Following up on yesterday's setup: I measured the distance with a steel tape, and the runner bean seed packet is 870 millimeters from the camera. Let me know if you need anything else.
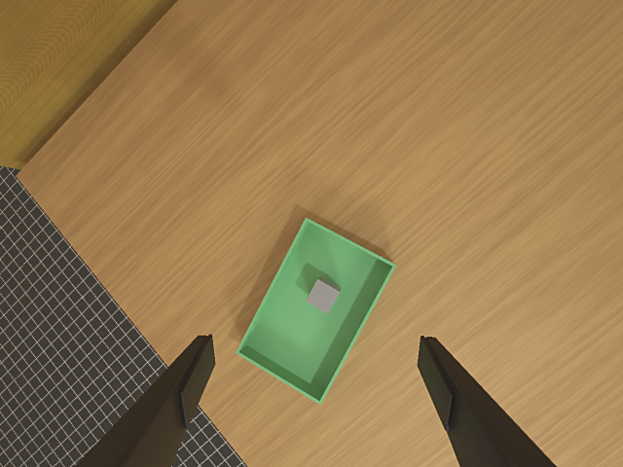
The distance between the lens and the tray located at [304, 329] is 442 millimeters.
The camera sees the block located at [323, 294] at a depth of 406 millimeters.
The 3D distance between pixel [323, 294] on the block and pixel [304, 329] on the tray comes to 71 millimeters.
